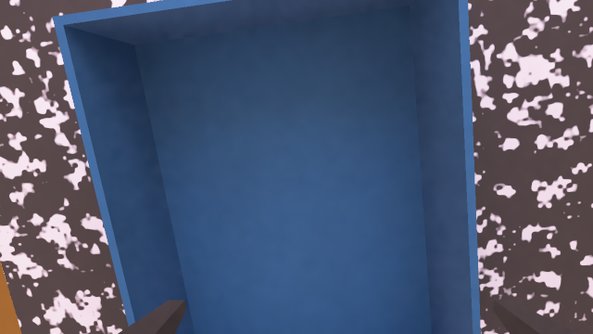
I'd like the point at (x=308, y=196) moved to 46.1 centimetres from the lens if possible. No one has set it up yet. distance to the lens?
Roughly 21.1 centimetres.
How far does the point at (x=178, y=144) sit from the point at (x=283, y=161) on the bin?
Roughly 6 centimetres.
